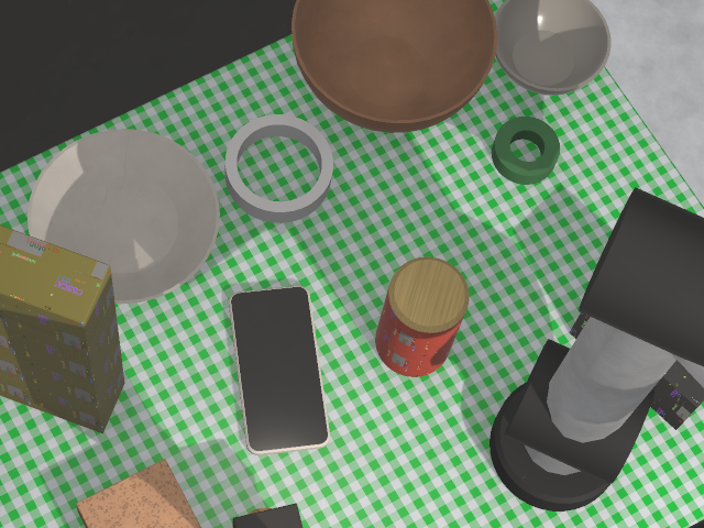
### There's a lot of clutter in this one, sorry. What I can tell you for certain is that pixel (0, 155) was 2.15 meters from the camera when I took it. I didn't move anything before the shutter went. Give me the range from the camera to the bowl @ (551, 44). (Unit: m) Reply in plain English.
It's 1.59 meters away.

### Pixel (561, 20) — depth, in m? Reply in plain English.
The depth is 1.59 meters.

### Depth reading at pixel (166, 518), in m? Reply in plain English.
That's 1.37 meters.

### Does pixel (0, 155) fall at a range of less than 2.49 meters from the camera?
Yes.

